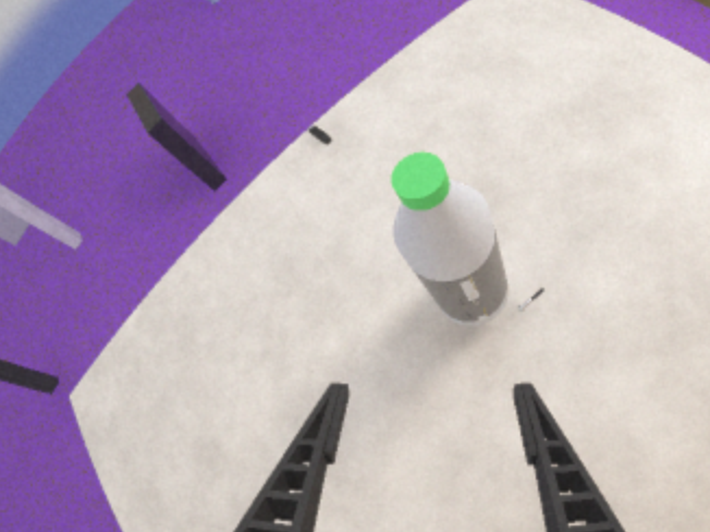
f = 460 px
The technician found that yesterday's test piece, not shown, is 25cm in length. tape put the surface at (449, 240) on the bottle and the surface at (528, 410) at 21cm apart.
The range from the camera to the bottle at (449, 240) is 35cm.
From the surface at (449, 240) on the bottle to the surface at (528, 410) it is 21cm.
